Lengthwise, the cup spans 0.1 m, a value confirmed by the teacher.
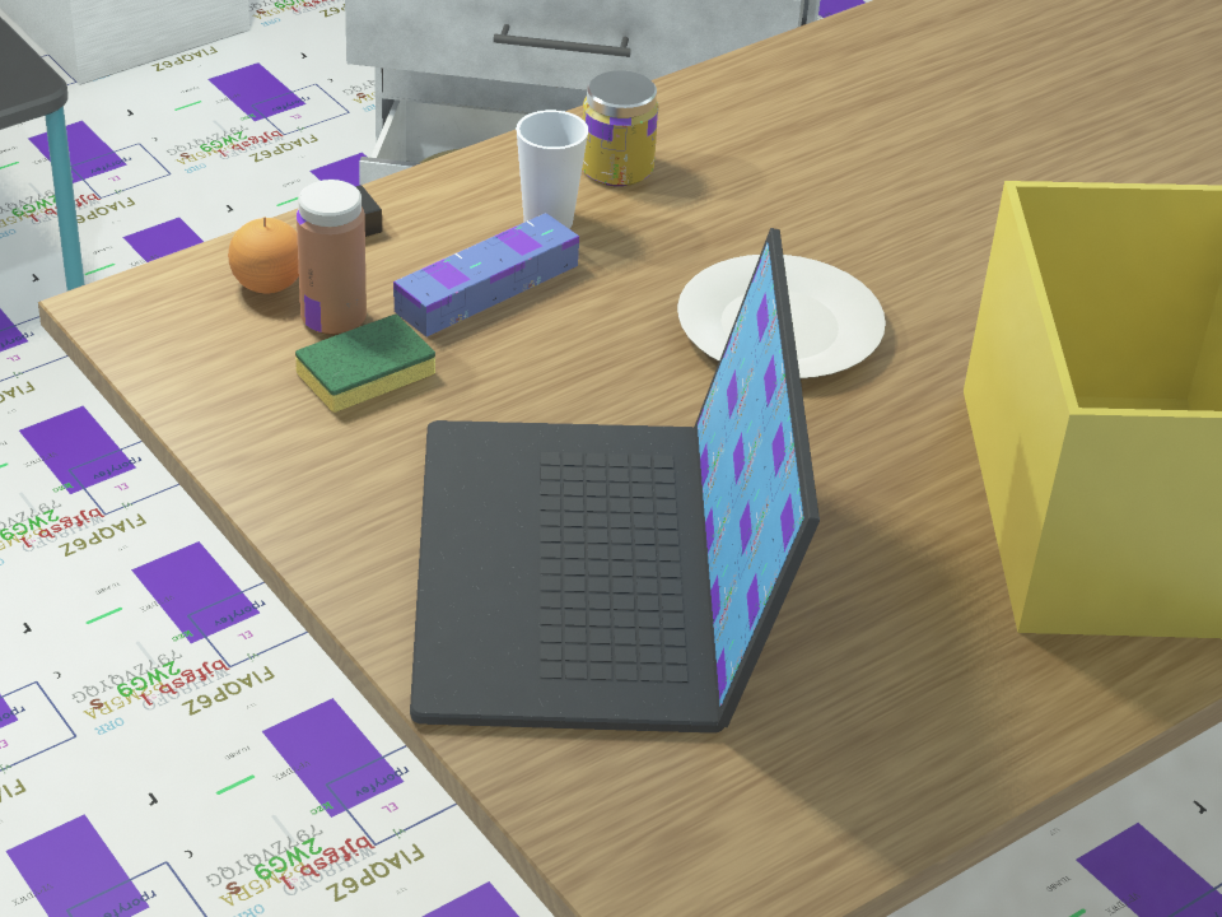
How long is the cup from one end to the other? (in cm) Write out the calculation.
True size ≈ 10.0 cm (given)
No estimate is needed, so the answer is 10.0 cm.
